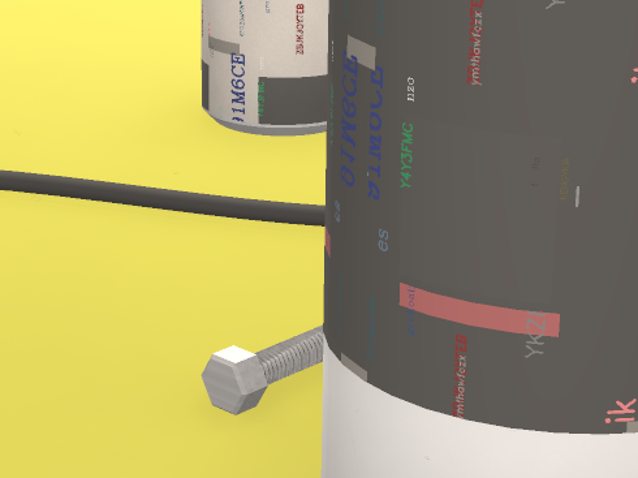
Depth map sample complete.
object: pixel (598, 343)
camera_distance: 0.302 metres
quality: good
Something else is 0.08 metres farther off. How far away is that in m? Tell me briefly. It works out to 0.382 metres.
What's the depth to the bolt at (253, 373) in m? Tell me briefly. The depth is 0.401 metres.
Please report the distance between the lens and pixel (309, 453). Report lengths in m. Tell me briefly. The camera is 0.387 metres from pixel (309, 453).
